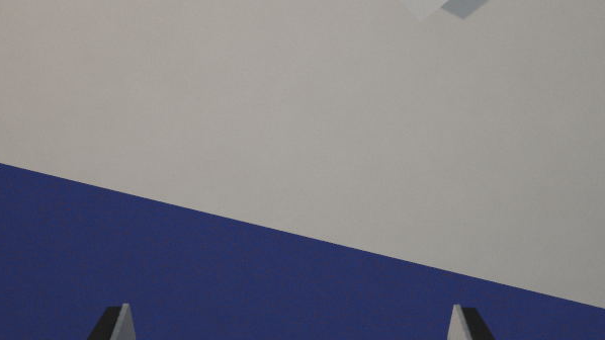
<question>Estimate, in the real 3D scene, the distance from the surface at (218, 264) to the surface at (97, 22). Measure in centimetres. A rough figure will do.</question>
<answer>144 centimetres</answer>
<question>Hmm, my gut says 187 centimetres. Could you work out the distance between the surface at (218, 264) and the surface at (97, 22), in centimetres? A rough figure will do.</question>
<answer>144 centimetres</answer>
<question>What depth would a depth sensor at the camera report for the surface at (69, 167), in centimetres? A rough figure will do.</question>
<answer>51 centimetres</answer>
